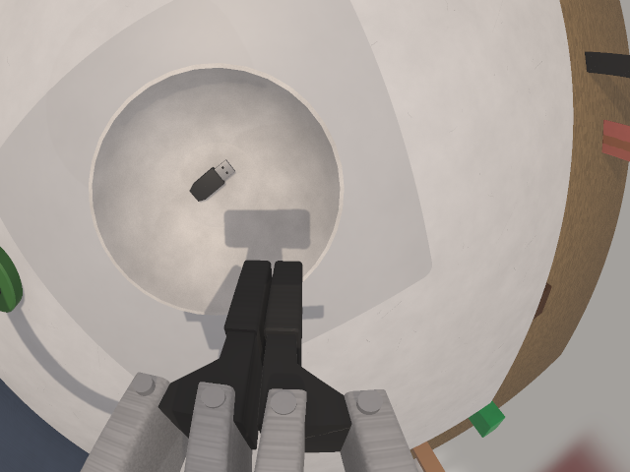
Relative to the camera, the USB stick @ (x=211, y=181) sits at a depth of 0.202m.
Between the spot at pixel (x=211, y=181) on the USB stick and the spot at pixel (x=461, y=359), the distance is 0.539m.
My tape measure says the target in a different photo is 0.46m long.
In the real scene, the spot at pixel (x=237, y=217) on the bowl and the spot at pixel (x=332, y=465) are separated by 0.718m, point to point.
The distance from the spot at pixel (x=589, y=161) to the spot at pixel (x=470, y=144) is 2.425m.
